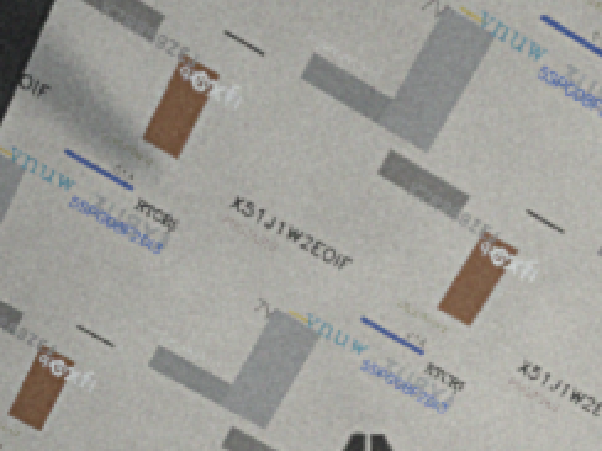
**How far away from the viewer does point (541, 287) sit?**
About 5.4in

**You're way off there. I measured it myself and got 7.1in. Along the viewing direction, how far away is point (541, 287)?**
7.1in

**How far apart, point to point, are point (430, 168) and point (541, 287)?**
About 2in

